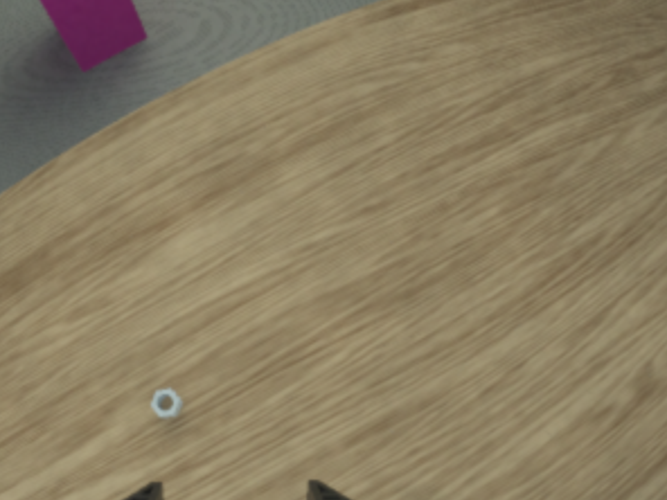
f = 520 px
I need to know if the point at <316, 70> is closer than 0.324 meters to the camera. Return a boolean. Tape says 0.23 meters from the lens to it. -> true
